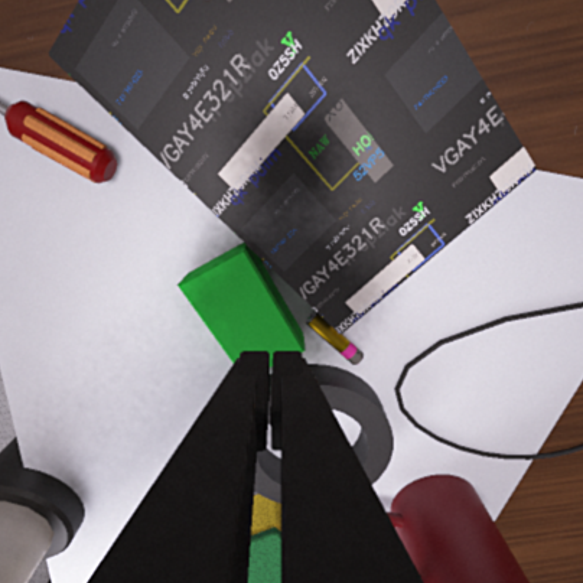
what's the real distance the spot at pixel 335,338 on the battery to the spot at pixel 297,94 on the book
12.7 centimeters
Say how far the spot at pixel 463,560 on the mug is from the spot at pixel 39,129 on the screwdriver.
33.2 centimeters
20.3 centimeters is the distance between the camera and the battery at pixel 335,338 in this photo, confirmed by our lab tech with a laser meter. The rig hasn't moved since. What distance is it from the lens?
20.3 centimeters
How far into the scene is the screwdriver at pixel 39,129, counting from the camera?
15.7 centimeters
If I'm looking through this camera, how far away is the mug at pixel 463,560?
19.7 centimeters
